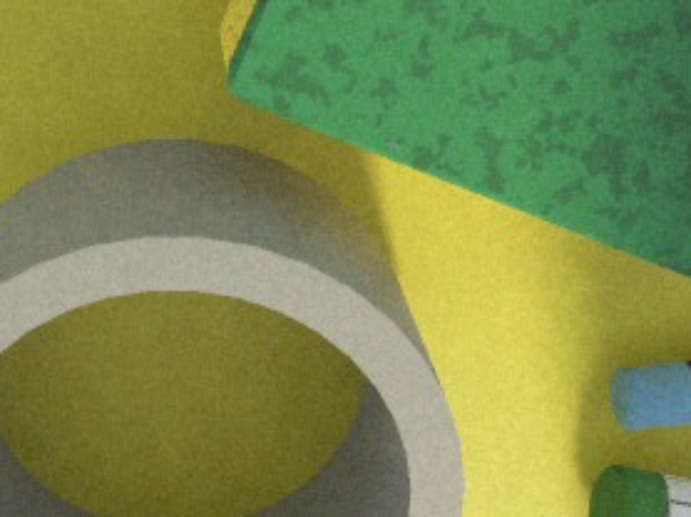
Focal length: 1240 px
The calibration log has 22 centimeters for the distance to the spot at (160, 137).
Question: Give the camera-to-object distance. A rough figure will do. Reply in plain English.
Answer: That's 22 centimeters.

